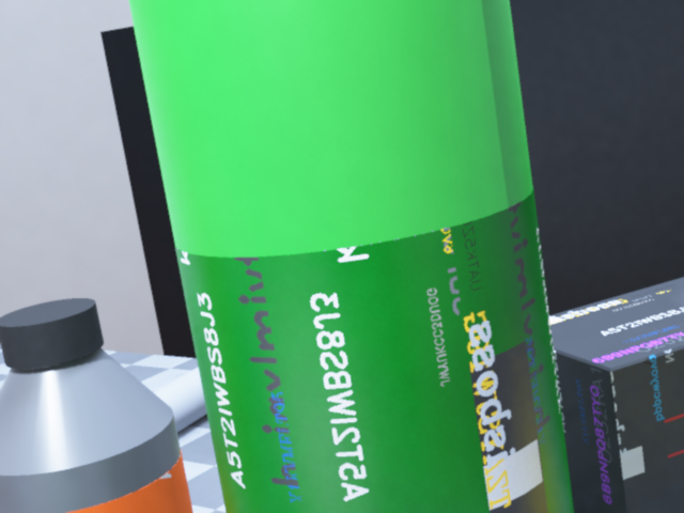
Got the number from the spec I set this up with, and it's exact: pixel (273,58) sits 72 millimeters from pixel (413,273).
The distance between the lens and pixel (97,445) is 453 millimeters.
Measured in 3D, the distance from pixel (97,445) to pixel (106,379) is 29 millimeters.
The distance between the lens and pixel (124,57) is 1510 millimeters.
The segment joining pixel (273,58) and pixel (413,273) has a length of 72 millimeters.
